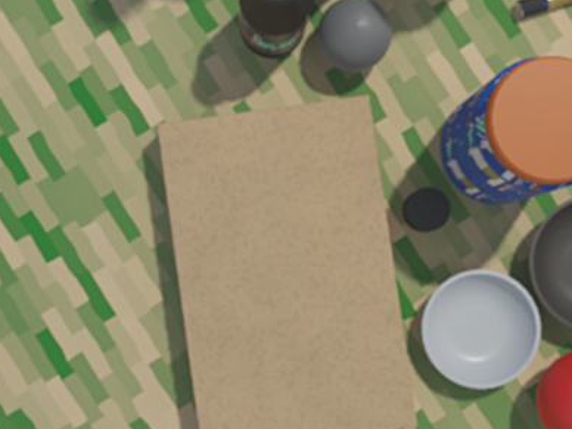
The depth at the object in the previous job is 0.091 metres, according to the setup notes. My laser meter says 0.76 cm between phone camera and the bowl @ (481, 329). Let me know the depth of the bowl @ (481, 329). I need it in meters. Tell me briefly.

That 0.76 cm doesn't fit this picture. I'd estimate 0.758 metres.

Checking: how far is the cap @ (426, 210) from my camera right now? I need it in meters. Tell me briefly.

It's roughly 0.745 metres from the lens.

